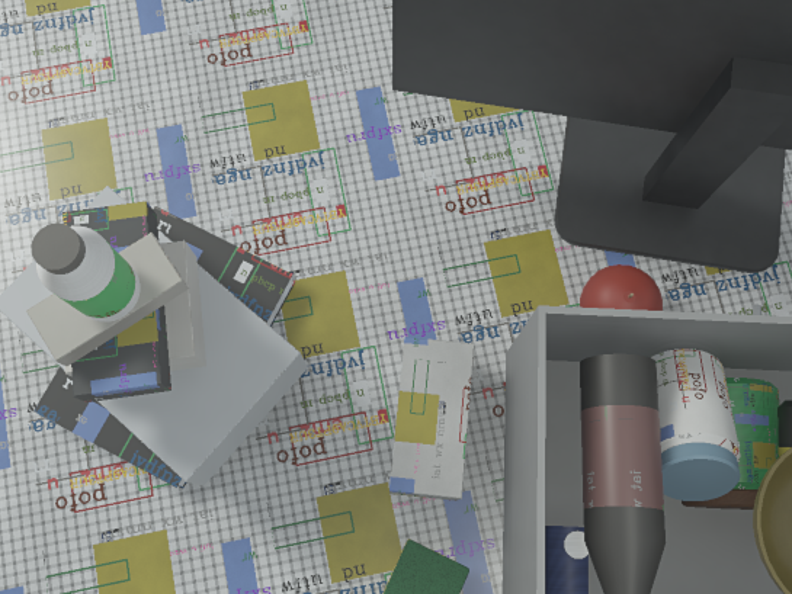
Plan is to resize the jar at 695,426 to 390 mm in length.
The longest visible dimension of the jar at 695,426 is 120 mm.
